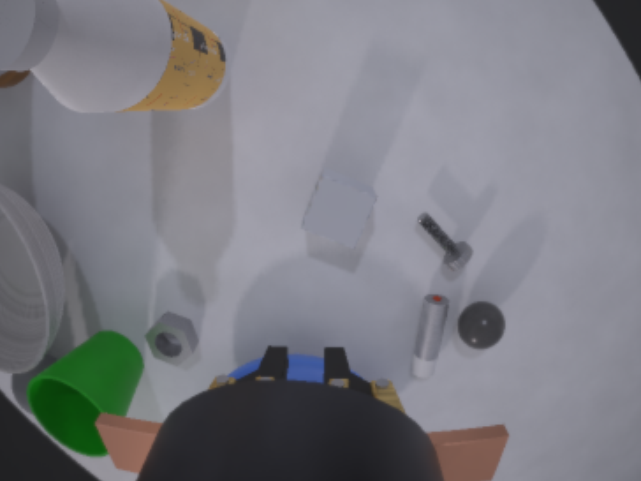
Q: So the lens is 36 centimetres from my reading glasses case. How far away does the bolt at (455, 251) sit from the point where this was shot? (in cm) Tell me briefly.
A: Maybe 29.3 centimetres.
